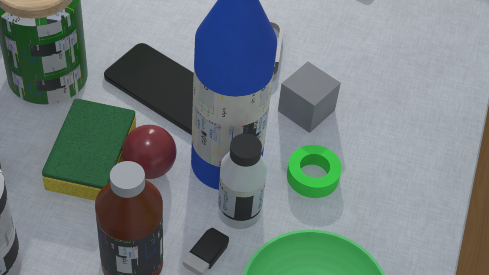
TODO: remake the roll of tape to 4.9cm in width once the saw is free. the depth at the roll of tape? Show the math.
Physical span ~ 5.5 cm
Edge pixels: (288, 165), (339, 177)
Apparent span = sqrt((339 - 288)**2 + (177 - 165)**2) = 52 px
Focal length ~ 940 px
Distance from the camera = focal length * physical span / apparent span = 940 * 5.5 / 52 = 99.4 cm
